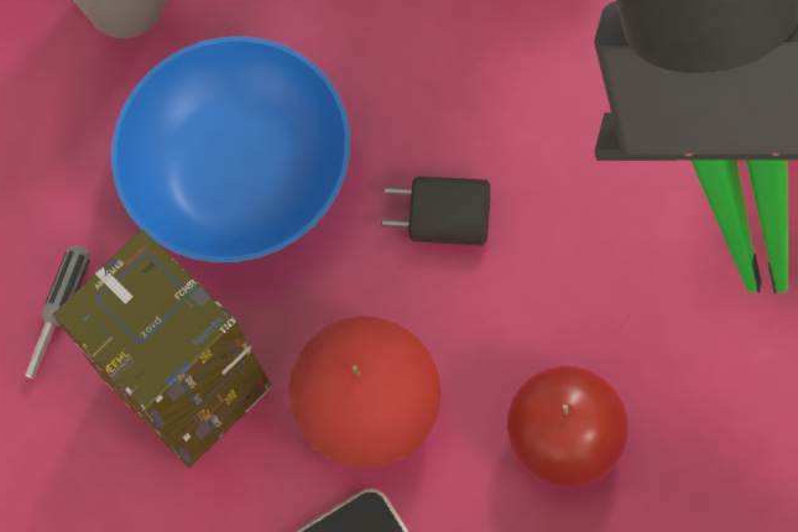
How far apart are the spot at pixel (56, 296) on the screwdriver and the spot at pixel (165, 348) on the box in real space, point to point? about 0.154 m
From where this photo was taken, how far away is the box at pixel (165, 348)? about 1.141 m
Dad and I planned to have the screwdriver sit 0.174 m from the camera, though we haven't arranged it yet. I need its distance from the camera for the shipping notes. about 1.282 m
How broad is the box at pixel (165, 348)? about 0.067 m
